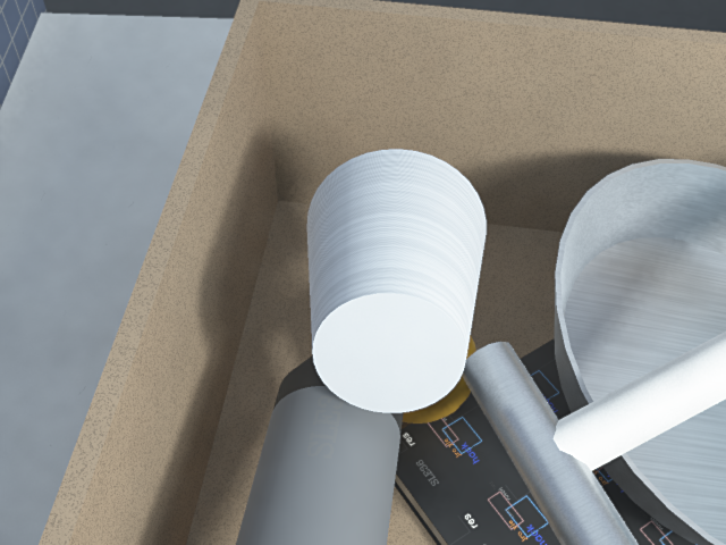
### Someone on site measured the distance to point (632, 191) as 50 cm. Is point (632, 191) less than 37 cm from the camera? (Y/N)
N

